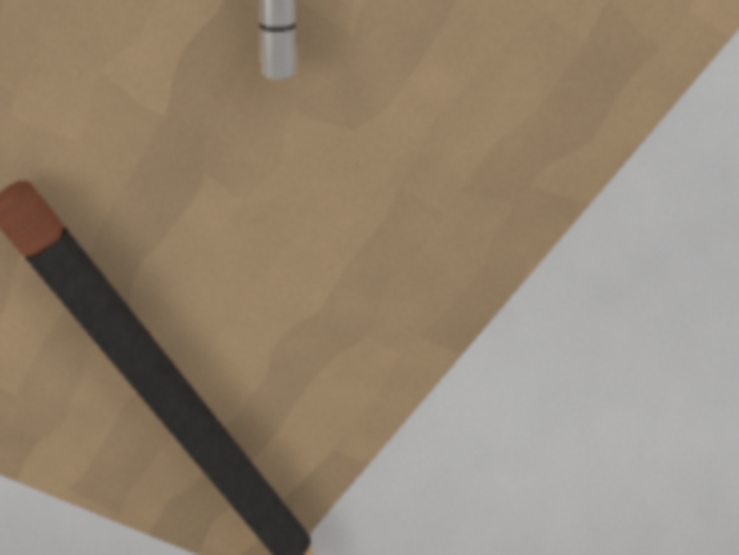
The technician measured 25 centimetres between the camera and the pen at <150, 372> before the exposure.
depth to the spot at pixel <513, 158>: 23 centimetres
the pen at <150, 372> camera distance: 25 centimetres
